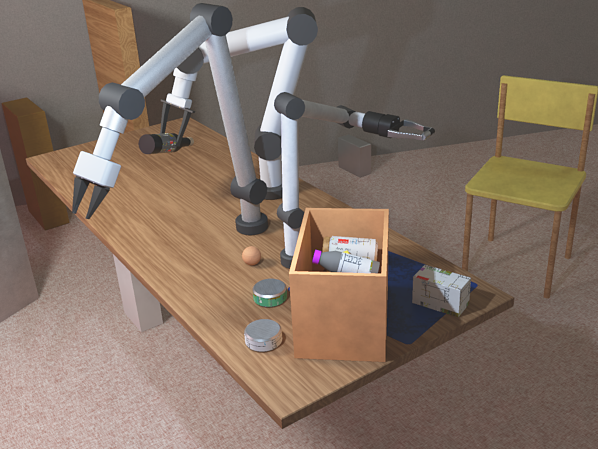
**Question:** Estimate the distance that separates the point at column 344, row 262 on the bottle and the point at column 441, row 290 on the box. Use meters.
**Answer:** 0.29 m.

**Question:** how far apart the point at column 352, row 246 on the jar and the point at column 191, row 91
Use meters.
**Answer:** 2.78 m.

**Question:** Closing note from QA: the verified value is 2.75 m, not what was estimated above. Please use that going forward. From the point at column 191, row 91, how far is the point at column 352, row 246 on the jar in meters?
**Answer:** 2.75 m.

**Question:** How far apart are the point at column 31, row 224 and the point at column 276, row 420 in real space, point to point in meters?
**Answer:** 2.99 m.

